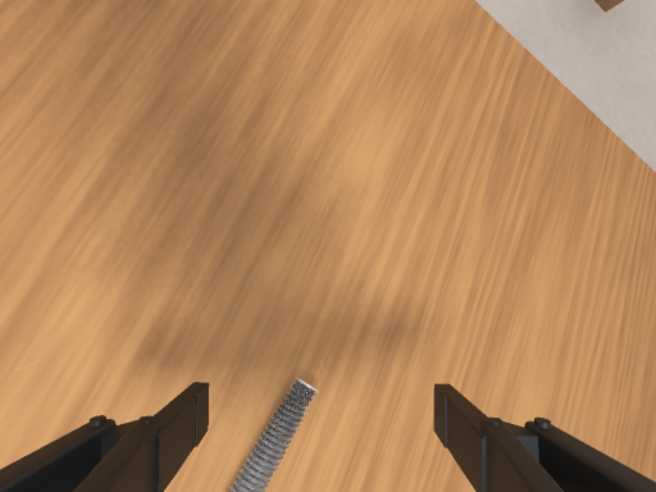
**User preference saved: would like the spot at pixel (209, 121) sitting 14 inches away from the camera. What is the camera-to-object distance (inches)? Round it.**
10

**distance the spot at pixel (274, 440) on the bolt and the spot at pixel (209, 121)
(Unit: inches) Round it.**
8

